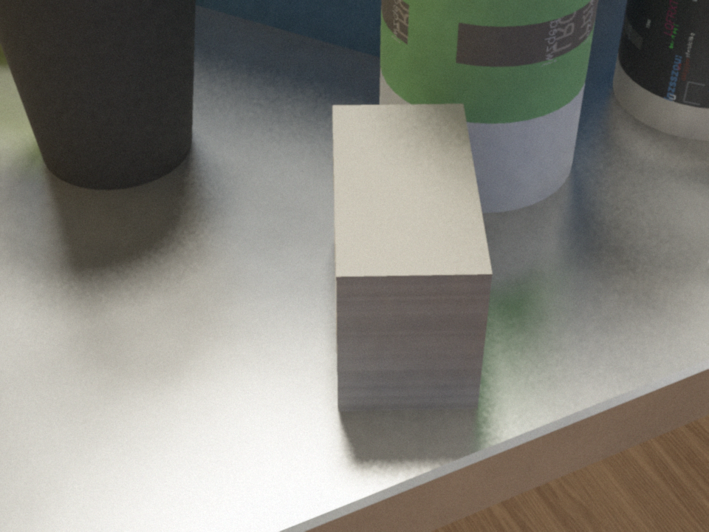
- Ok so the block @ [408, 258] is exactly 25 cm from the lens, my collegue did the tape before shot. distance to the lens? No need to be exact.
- 25 cm
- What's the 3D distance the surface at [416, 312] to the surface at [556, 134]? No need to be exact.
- ~9 cm
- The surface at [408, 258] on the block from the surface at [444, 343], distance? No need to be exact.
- ~2 cm
